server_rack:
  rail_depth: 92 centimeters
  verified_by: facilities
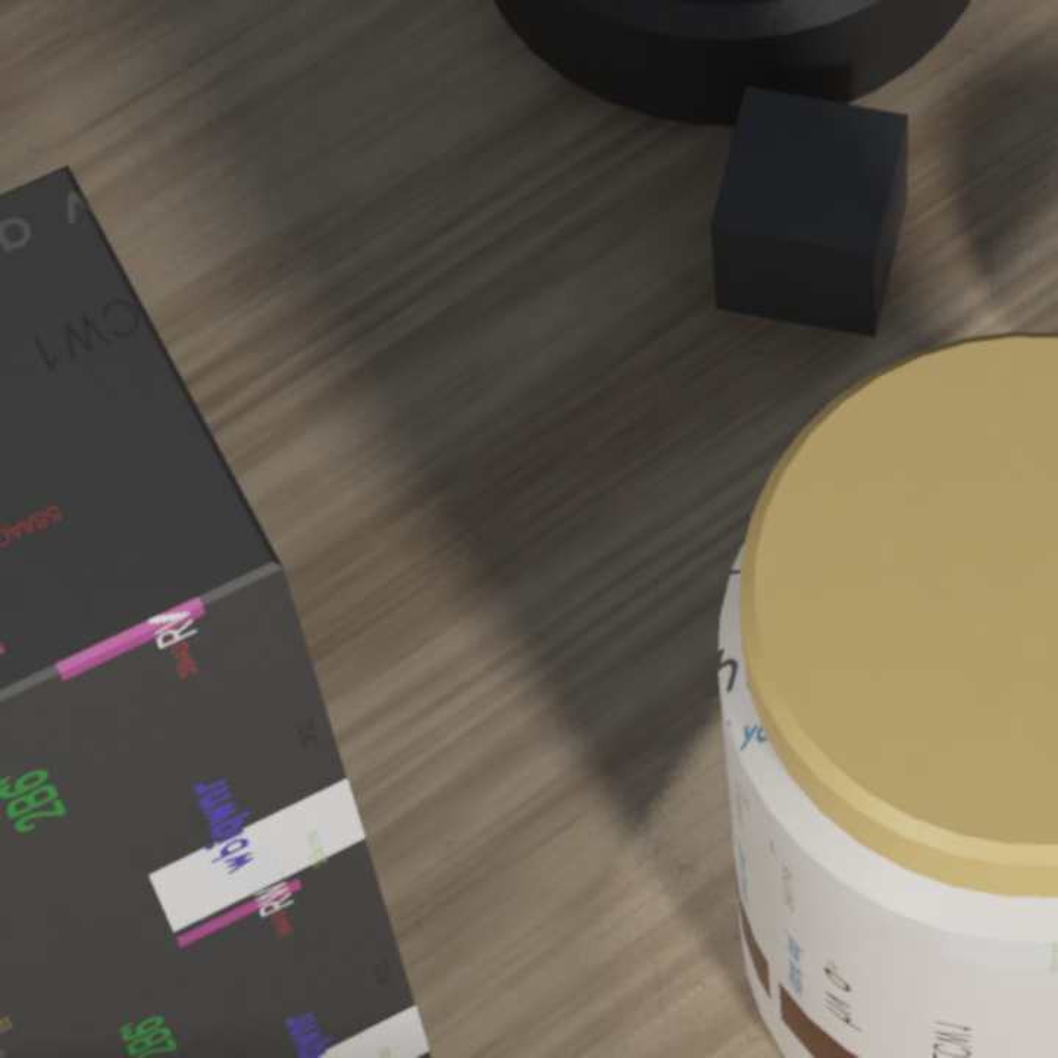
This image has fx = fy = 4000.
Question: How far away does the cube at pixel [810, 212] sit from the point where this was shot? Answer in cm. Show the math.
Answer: Real size ≈ 3.1 cm
Edge pixels: (718, 195), (899, 227)
Size in the image = √((899 - 718)² + (227 - 195)²) = 184 px
Distance from the camera = focal length × real size / size in the image = 4000 × 3.1 / 184 = 67.4 cm
